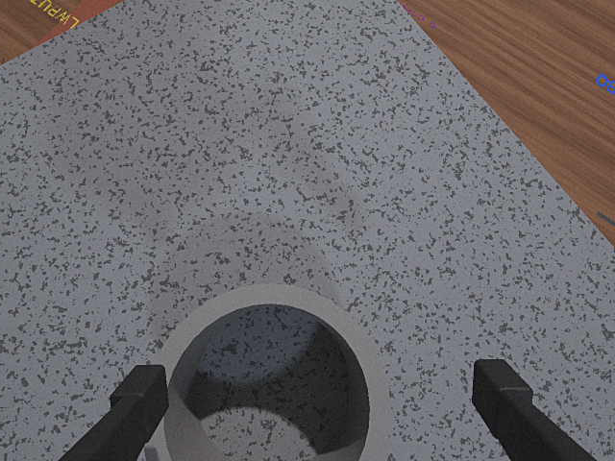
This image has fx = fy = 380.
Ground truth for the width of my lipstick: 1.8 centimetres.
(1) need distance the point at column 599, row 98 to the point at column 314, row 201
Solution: approx. 18.7 centimetres
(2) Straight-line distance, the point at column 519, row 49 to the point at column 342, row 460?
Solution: approx. 25.2 centimetres
